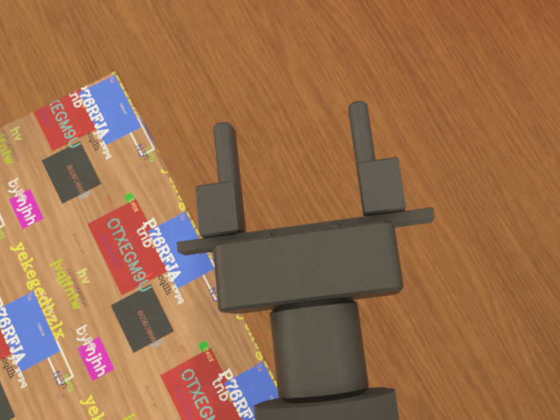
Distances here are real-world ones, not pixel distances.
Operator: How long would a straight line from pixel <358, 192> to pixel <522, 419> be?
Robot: 0.652 meters
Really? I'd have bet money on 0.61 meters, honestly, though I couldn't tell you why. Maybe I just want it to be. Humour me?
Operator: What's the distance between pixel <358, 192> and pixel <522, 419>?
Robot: 0.652 meters
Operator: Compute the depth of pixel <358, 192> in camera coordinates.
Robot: 1.504 meters
